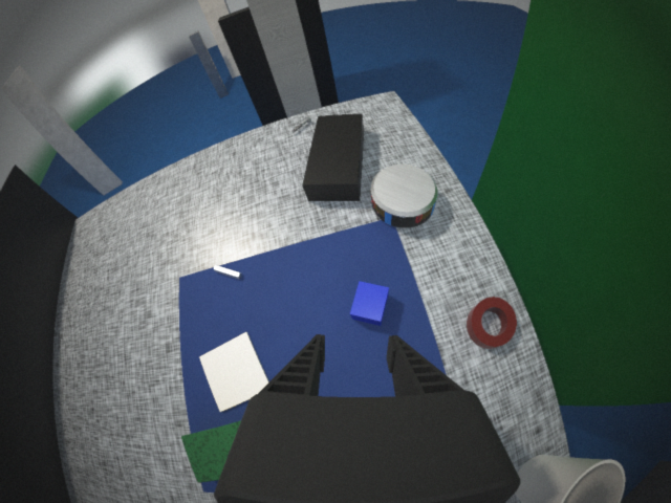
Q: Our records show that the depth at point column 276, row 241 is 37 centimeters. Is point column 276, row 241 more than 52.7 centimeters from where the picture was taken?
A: nope
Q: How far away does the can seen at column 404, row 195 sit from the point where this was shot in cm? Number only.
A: 32.8
